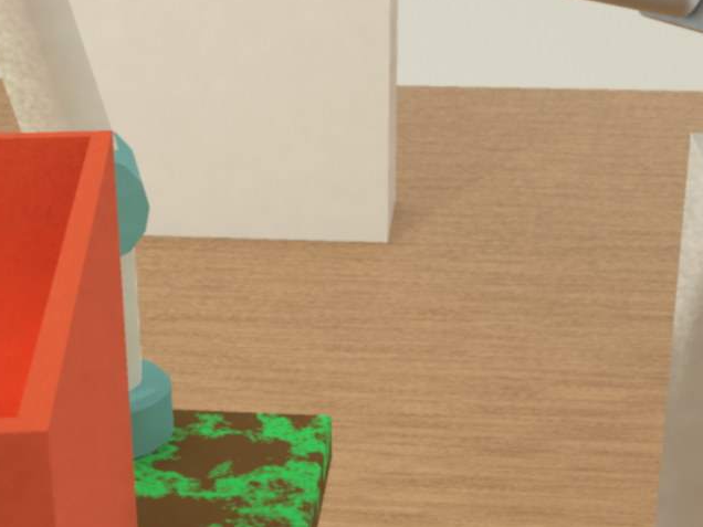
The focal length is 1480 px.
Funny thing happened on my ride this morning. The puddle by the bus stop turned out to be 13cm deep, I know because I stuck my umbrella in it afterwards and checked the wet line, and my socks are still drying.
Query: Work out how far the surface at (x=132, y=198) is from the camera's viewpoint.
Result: roughly 73.7cm
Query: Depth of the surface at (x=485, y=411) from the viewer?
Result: roughly 264.2cm
